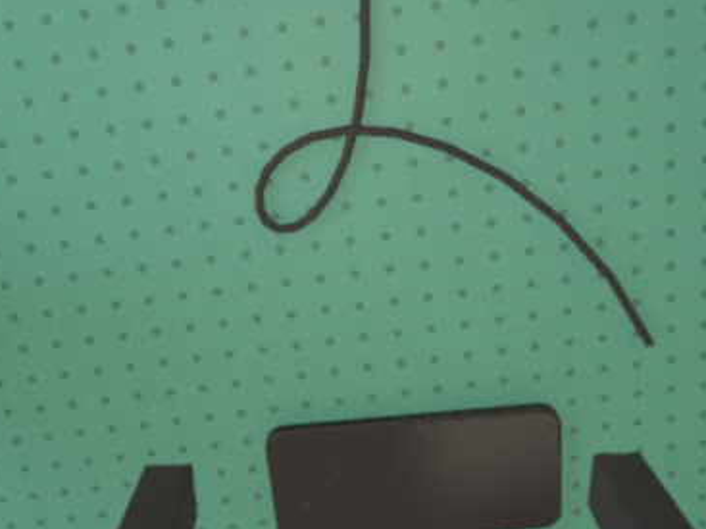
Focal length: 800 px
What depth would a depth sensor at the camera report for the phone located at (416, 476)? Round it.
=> About 39 cm.
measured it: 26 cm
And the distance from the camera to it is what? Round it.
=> 26 cm.
